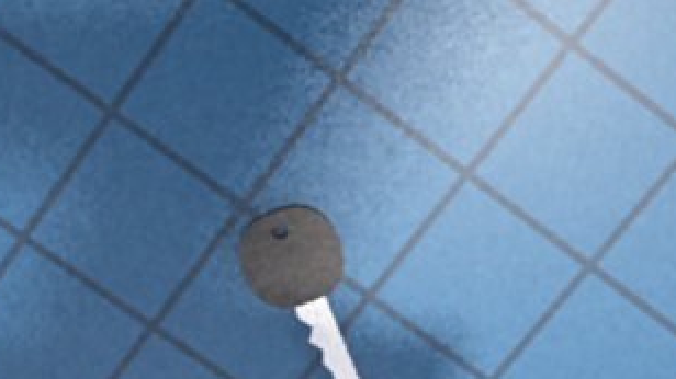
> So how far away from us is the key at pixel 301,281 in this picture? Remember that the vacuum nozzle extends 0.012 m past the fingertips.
Approximately 0.211 m.
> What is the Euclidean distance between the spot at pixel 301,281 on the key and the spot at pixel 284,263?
It comes to 0.006 m.
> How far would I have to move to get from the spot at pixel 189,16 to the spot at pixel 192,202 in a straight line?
About 0.045 m.
